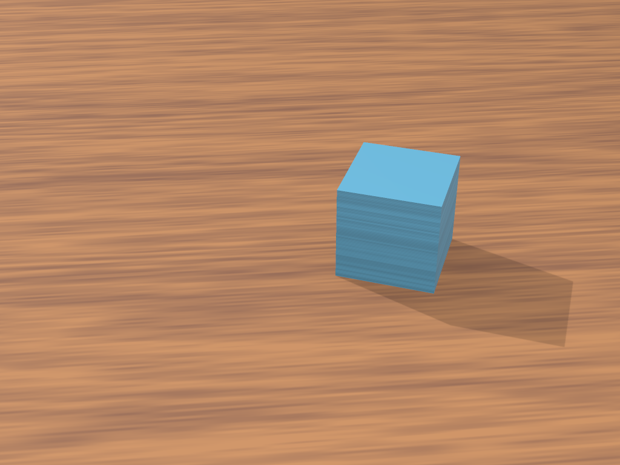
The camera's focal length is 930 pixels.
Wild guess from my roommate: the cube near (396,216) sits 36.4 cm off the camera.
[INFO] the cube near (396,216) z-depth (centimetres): 32
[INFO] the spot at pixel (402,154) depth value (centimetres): 34.2
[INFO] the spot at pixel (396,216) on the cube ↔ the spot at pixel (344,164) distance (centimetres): 9.4
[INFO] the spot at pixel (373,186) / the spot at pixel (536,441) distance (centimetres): 10.2
